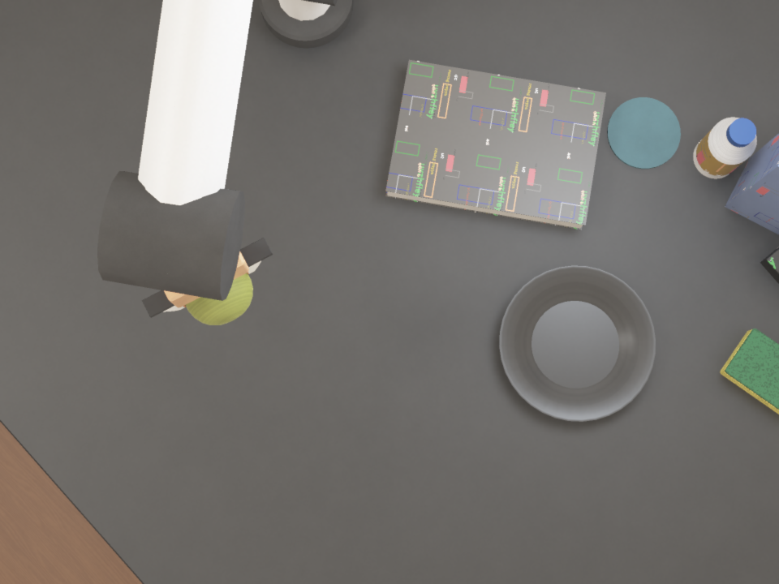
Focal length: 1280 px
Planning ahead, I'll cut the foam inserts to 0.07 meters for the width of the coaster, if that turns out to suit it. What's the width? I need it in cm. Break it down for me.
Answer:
Distance ≈ 153.0 cm
Endpoints: (607, 133), (680, 133)
Apparent size = 680 - 607 = 73 px
True size = distance × apparent size / focal length = 153.0 × 73 / 1280 = 8.7 cm
